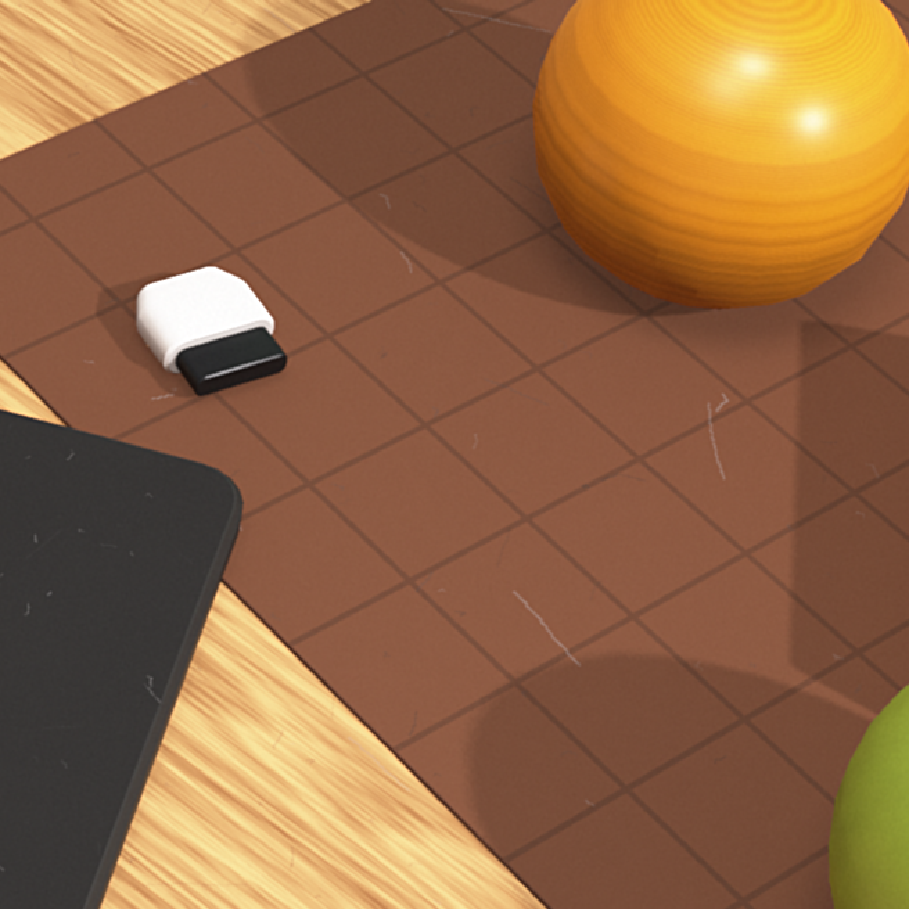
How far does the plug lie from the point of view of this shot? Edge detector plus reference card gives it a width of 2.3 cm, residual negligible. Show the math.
Real size ≈ 2.3 cm (given)
Edge pixels: (150, 348), (267, 312)
Apparent size = √((267 - 150)² + (348 - 312)²) = 122 px
Focal length ≈ 3410 px
Distance from the camera = focal length · real size / apparent size = 3410 · 2.3 / 122 = 64.3 cm
